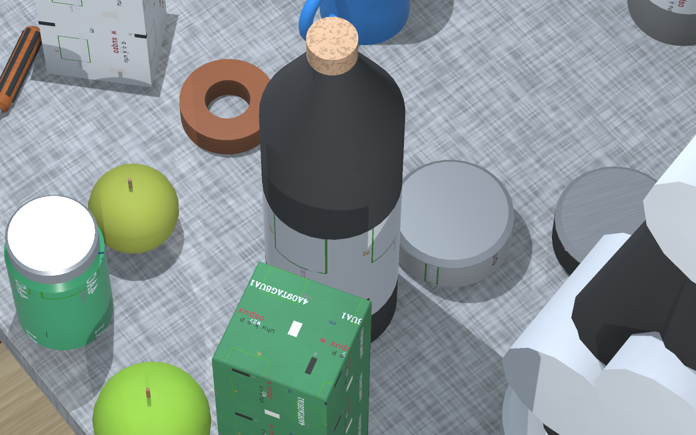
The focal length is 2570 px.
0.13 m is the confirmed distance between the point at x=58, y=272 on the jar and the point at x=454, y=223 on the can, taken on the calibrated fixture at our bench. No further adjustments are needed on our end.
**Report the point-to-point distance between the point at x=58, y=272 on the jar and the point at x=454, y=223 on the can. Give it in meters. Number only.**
0.13

